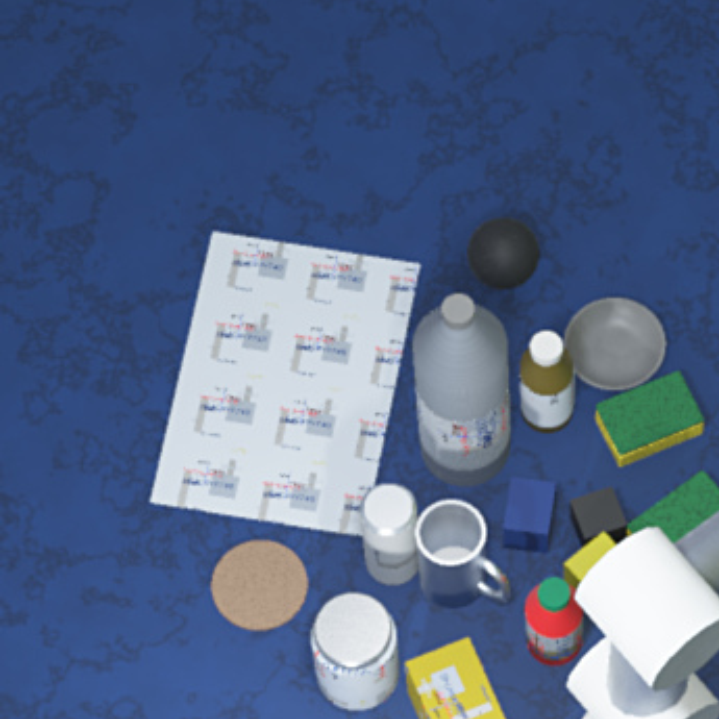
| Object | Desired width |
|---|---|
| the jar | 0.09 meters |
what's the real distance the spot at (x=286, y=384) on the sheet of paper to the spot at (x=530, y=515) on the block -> about 0.29 meters
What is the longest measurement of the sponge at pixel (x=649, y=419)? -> about 0.09 meters
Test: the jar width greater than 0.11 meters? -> no
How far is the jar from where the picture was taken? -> about 4.17 meters
